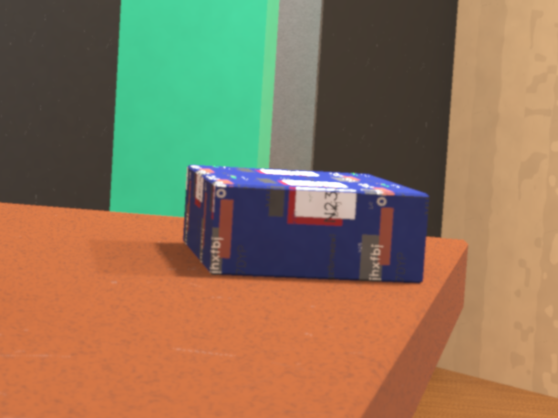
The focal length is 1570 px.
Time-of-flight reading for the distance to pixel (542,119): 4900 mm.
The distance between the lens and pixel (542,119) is 4900 mm.
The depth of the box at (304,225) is 579 mm.
